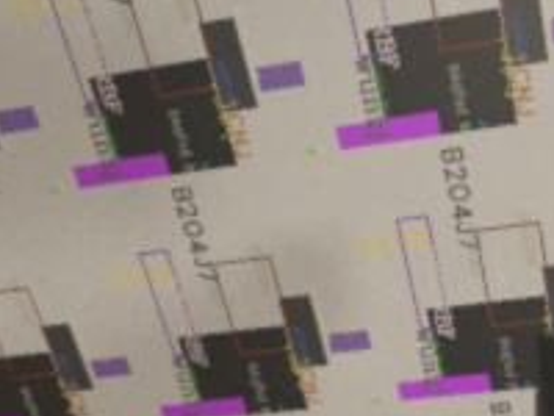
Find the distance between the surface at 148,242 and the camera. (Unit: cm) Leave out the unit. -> 20.5
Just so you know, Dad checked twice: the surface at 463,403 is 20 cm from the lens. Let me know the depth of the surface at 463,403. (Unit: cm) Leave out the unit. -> 20
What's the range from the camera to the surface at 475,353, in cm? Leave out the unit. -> 19.5
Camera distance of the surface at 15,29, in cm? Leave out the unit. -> 20.5
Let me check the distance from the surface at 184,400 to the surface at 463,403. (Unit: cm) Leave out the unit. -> 6.7
